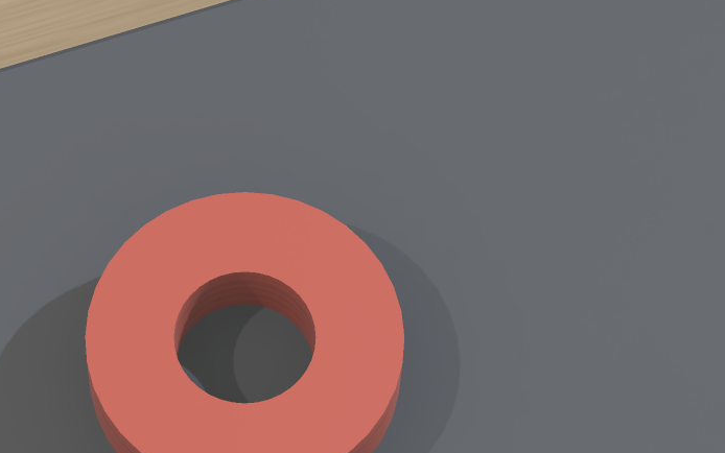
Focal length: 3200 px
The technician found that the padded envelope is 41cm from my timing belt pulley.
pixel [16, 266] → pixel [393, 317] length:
9cm
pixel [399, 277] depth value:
75cm
